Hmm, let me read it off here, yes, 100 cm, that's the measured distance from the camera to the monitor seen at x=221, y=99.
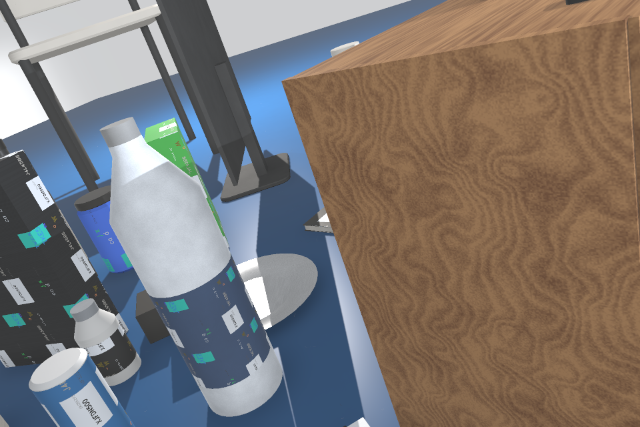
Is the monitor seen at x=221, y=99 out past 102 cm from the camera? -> no
